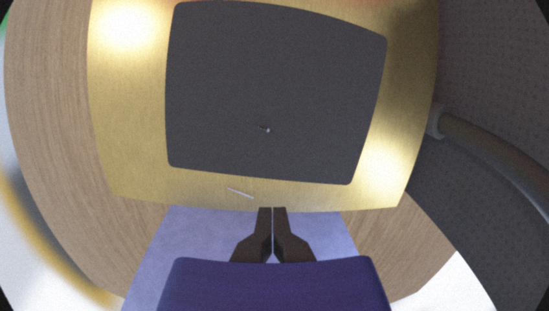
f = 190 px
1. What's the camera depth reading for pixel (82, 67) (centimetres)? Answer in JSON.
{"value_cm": 80.8}
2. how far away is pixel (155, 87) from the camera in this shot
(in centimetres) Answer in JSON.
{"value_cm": 29.8}
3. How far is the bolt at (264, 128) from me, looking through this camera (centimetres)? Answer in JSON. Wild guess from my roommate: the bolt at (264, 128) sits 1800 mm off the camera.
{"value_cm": 33.8}
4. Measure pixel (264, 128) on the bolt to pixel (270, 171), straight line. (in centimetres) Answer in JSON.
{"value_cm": 9.3}
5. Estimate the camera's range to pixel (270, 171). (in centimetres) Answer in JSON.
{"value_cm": 38.3}
